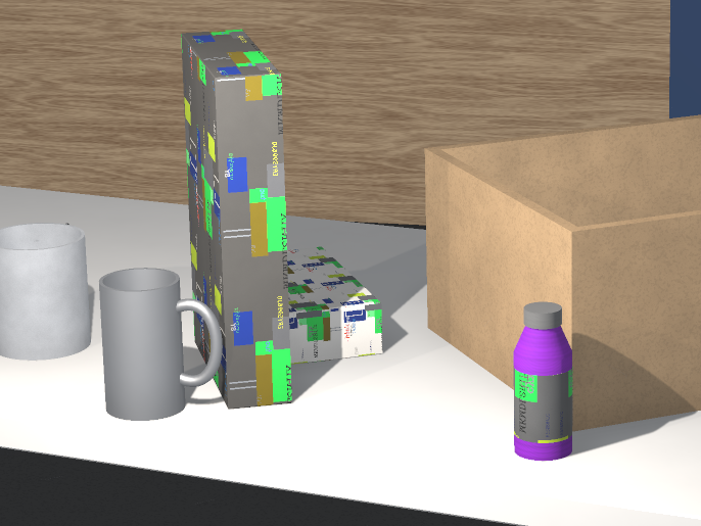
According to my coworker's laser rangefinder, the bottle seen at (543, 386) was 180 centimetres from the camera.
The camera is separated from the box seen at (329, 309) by 202 centimetres.
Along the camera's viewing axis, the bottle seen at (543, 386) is 180 centimetres out.
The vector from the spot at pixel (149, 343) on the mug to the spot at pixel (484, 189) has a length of 28 centimetres.
